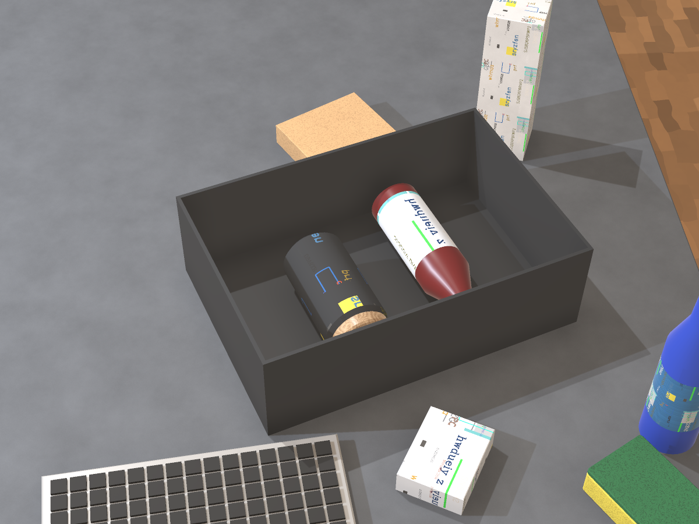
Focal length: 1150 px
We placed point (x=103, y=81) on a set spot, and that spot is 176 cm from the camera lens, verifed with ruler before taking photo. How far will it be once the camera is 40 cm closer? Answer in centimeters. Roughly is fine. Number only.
136
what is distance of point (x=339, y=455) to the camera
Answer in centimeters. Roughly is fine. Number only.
128
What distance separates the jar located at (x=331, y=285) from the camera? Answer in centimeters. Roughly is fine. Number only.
137
